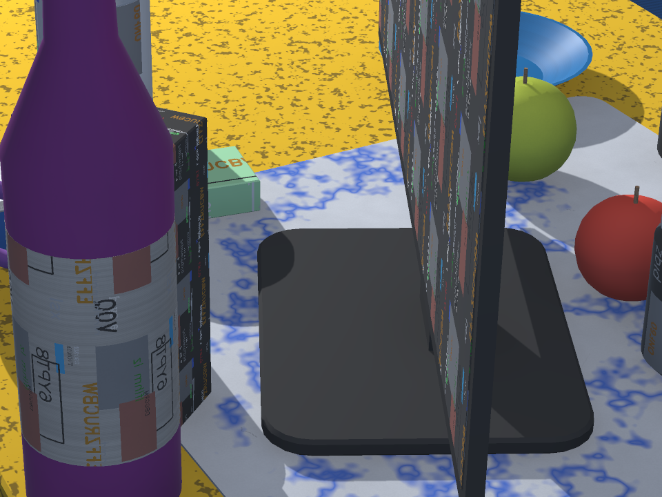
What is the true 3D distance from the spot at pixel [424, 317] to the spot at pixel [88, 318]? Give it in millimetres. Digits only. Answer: 258
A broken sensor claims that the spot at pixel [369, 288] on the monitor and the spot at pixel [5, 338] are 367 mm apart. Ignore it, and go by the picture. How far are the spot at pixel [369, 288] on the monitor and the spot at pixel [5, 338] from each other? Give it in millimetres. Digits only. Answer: 205
